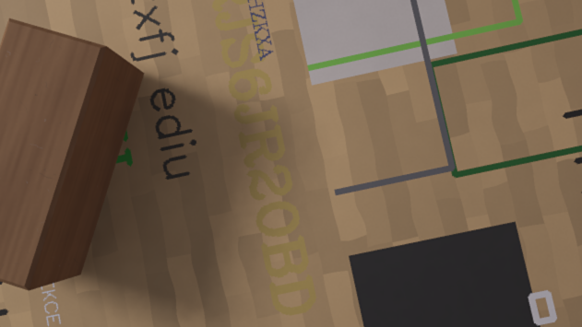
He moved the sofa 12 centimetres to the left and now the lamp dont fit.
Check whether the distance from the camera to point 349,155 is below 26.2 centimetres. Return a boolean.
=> true
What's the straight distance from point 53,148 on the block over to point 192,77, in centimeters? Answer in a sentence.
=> Between point 53,148 on the block and point 192,77, the distance is 6.4 centimetres.
